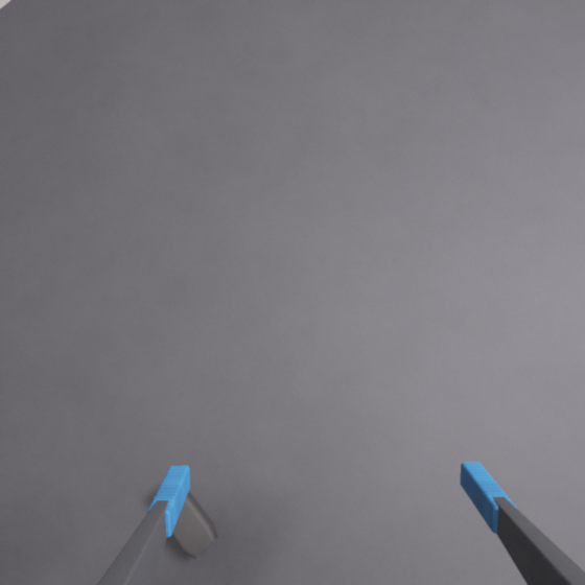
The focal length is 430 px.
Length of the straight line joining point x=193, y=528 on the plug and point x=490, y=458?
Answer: 0.14 m
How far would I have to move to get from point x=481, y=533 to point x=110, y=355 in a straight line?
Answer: 0.21 m
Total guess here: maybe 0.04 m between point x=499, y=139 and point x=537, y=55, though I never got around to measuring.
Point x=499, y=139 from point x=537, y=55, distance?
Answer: 0.08 m
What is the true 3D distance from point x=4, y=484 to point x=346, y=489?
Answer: 0.17 m
